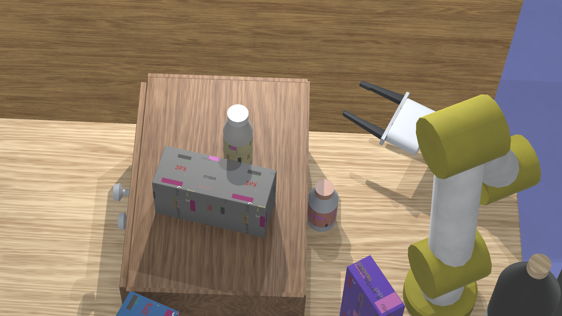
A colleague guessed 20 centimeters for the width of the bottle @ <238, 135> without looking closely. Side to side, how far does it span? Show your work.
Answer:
Distance: about 179.3 cm
Opposite edges: (223, 134), (252, 134)
Span in the image = 252 - 223 = 29 px
Focal length: about 1260 px
True span = distance * span in the image / focal length = 179.3 * 29 / 1260 = 4.1 cm
